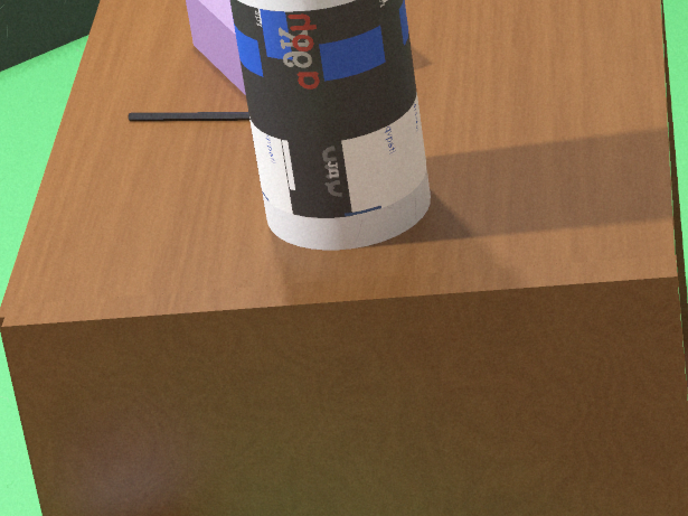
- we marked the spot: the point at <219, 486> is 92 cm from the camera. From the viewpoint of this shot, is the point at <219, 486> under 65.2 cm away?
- no
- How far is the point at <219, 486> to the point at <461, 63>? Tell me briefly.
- It comes to 18.7 cm.
